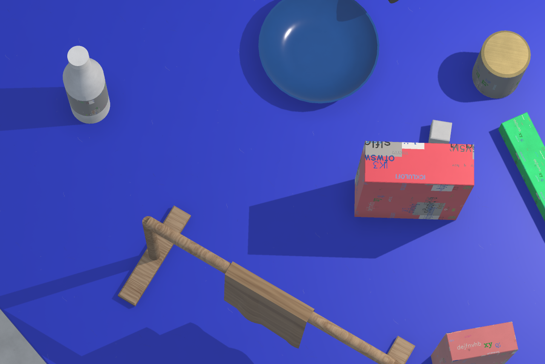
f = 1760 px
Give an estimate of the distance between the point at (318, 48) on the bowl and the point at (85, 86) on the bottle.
about 0.39 metres

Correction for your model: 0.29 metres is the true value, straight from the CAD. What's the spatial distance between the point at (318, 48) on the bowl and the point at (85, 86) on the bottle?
0.29 metres

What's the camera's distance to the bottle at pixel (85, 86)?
about 1.87 metres

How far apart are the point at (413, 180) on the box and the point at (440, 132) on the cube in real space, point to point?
about 0.17 metres

